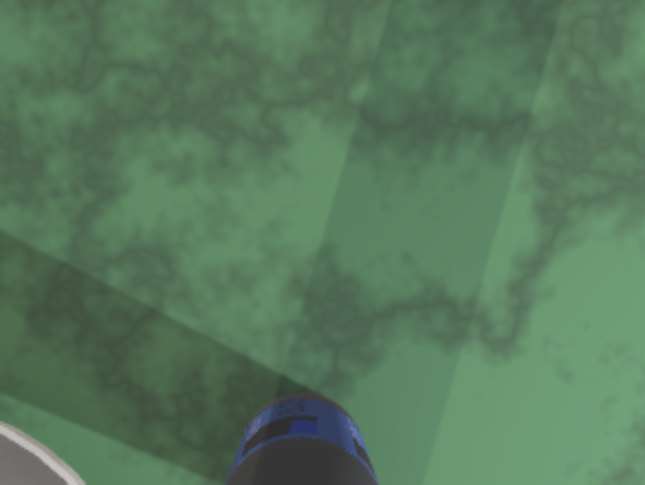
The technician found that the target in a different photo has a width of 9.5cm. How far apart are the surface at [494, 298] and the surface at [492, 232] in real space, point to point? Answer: about 2.9cm
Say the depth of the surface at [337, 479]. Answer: about 18.5cm
